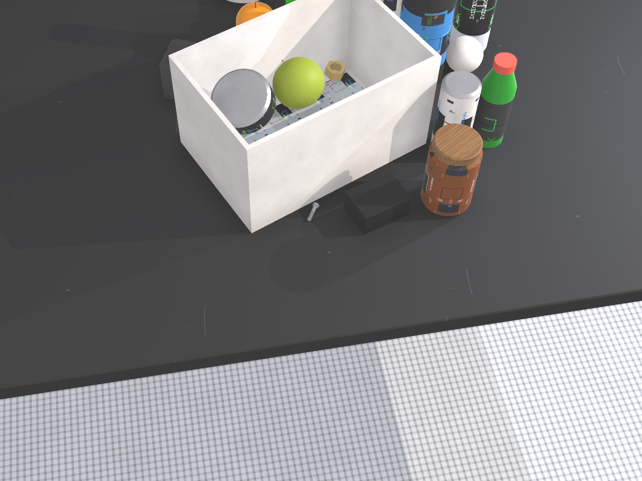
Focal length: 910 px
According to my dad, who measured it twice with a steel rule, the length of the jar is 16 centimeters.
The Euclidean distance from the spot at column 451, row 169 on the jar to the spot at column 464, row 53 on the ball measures 35 centimeters.
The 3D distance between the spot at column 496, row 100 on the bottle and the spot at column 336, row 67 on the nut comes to 29 centimeters.
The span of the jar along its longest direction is 16 centimeters.
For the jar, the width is 8 centimeters.
